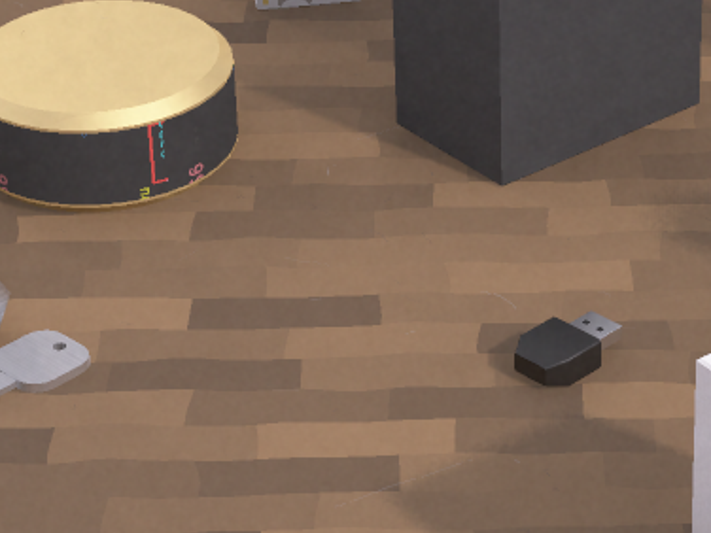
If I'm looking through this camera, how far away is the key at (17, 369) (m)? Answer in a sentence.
The key at (17, 369) has a depth from the camera of 0.817 m.
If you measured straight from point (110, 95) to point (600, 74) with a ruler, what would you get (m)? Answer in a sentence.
In the real scene, point (110, 95) and point (600, 74) are separated by 0.153 m, point to point.
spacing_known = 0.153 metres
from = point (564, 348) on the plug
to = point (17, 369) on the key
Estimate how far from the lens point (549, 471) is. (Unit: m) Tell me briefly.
Point (549, 471) has a depth from the camera of 0.769 m.
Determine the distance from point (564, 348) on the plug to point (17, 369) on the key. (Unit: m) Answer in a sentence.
The 3D distance between point (564, 348) on the plug and point (17, 369) on the key comes to 0.153 m.
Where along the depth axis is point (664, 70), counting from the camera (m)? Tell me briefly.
Along the camera's viewing axis, point (664, 70) is 0.922 m out.
